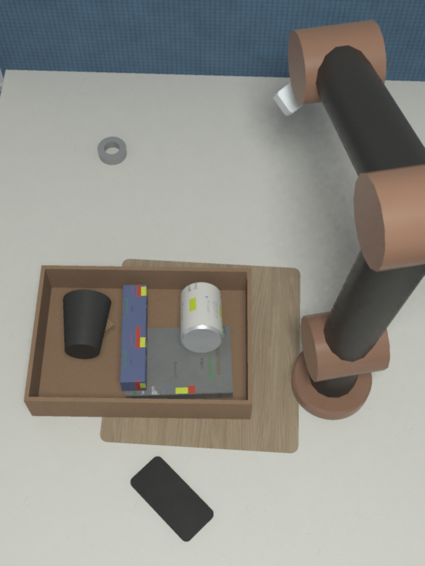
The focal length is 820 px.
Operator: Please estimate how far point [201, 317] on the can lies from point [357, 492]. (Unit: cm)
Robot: 39.3cm.
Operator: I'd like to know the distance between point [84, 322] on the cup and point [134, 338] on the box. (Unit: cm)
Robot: 9.1cm.
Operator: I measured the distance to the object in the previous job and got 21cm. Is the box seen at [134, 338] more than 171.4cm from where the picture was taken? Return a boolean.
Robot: False
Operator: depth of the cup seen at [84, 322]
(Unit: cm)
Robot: 140cm.
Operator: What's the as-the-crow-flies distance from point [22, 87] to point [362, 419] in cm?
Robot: 101.5cm.
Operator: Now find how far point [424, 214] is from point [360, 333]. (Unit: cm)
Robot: 34cm.
